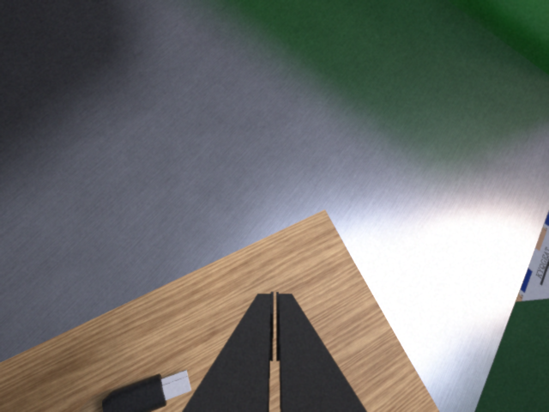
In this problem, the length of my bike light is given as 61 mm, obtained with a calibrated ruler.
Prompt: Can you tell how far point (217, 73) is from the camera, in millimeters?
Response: 301

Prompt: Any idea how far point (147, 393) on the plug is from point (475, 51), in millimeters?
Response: 442

